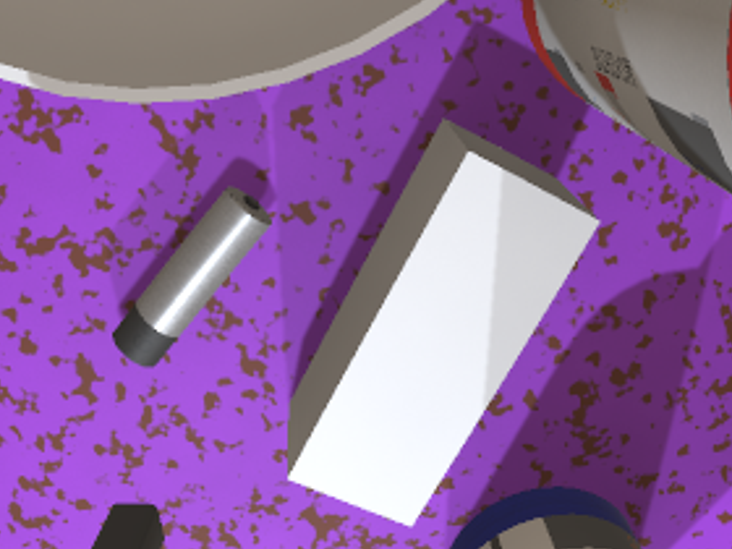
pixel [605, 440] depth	0.27 meters
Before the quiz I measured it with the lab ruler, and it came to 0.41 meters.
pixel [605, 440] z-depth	0.41 meters
